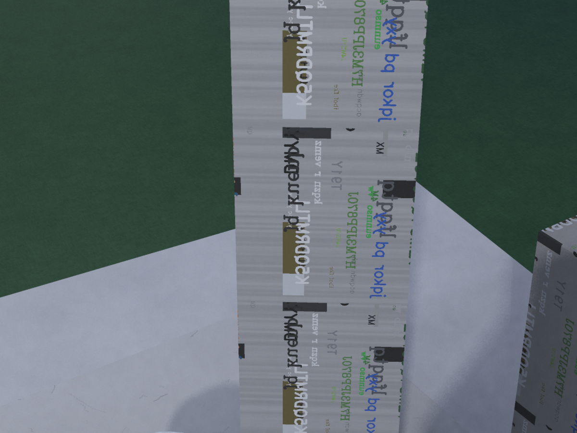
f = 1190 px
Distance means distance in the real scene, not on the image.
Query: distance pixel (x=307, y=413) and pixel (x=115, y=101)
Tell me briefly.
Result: Just about 2.298 meters.
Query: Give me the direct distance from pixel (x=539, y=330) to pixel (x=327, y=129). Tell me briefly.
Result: Looks like 0.188 meters.
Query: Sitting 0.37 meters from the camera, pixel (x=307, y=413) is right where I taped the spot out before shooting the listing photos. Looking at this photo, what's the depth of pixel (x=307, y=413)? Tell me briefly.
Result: The depth is 0.37 meters.
